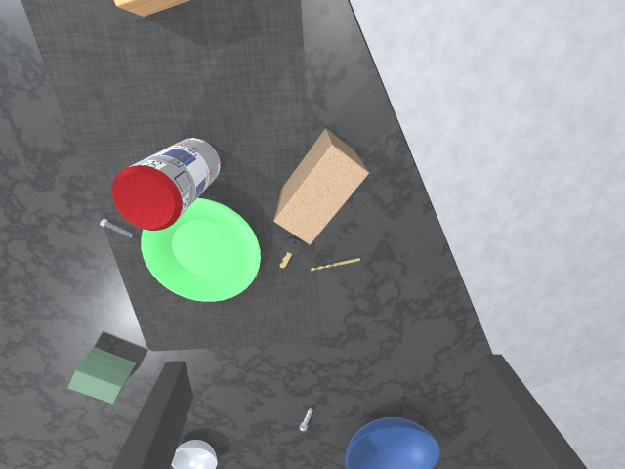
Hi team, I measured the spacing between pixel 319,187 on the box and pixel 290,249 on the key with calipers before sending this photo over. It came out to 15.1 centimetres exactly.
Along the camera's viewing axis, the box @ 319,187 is 28.3 centimetres out.
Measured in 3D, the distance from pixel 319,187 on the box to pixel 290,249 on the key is 15.1 centimetres.
